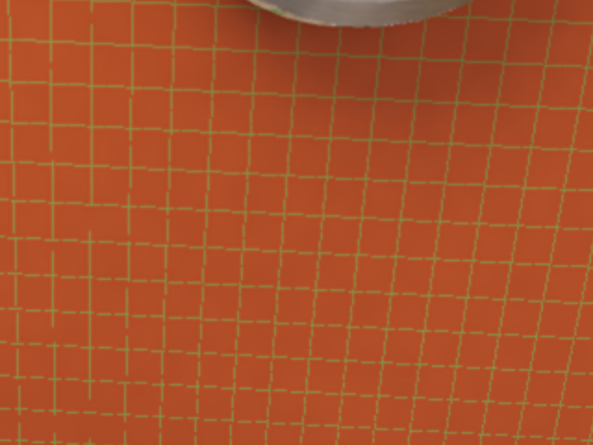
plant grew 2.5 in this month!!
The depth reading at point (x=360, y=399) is 8 in.
